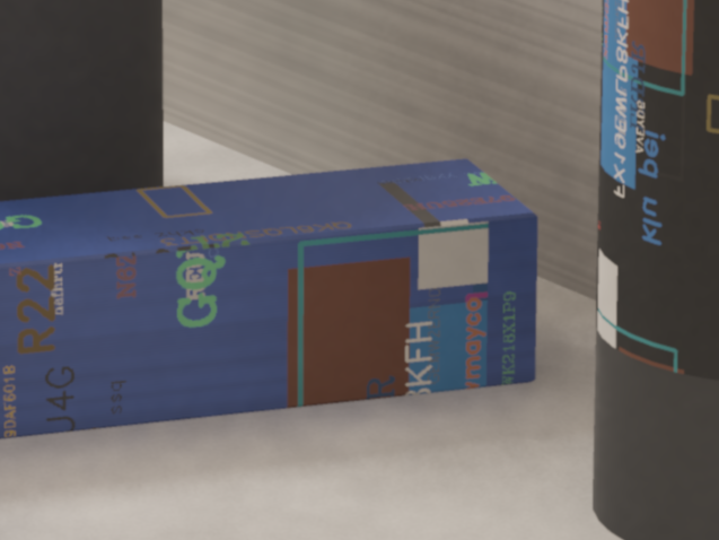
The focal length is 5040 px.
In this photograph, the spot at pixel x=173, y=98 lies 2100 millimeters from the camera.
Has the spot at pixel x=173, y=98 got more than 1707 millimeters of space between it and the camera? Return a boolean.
true
